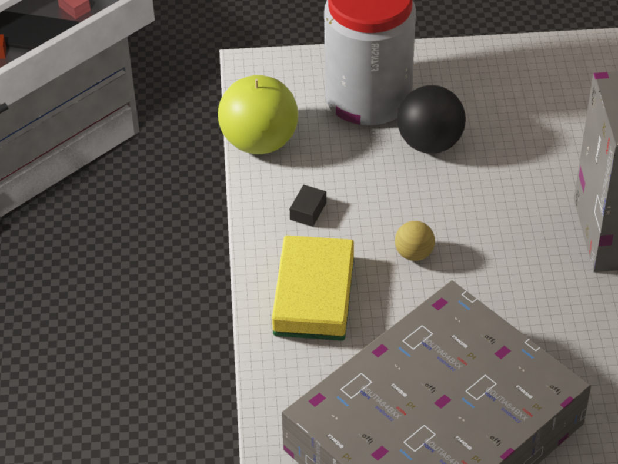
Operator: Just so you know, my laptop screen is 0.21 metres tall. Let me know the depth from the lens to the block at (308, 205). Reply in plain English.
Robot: The camera sees the block at (308, 205) at a depth of 1.57 metres.
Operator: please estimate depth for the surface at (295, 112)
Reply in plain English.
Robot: The surface at (295, 112) sits 1.61 metres from the camera.
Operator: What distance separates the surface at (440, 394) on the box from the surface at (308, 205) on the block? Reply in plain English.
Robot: The 3D distance between the surface at (440, 394) on the box and the surface at (308, 205) on the block comes to 0.27 metres.
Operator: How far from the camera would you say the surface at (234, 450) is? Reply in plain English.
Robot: The depth of the surface at (234, 450) is 2.51 metres.
